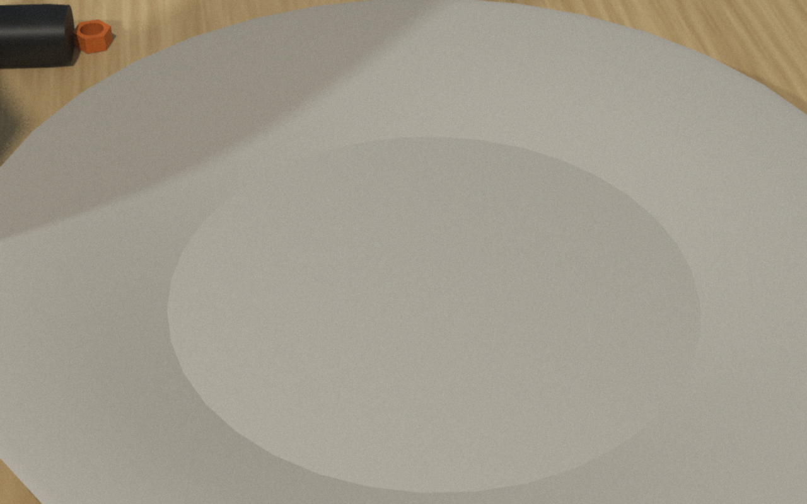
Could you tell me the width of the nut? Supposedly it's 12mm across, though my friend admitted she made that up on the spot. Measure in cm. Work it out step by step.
Depth ≈ 43.4 cm
Edge pixels: (74, 39), (111, 33)
Span in pixels = √((111 - 74)² + (39 - 33)²) = 37 px
Focal length ≈ 1500 px
Real span = depth × span in pixels / focal length = 43.4 × 37 / 1500 = 1.1 cm
